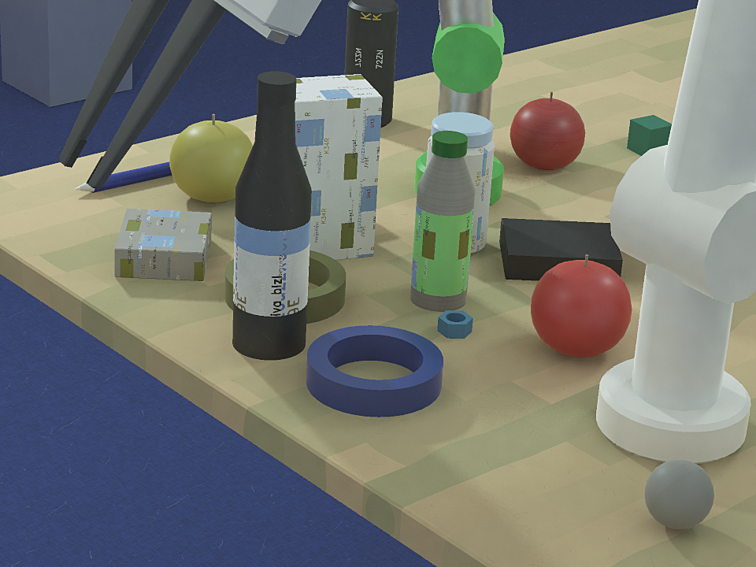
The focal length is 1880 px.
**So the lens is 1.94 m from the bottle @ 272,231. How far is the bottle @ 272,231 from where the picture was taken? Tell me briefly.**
The bottle @ 272,231 sits 1.94 m from the camera.

